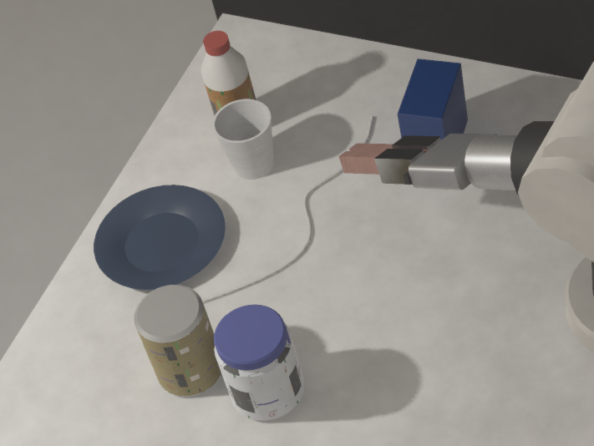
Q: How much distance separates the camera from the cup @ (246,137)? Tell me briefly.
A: The cup @ (246,137) is at a depth of 1.86 metres.
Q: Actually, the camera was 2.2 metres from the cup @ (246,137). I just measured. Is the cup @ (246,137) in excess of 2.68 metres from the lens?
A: No.
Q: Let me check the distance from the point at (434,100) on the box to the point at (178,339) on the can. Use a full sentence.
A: The Euclidean distance from the point at (434,100) on the box to the point at (178,339) on the can measures 0.49 metres.
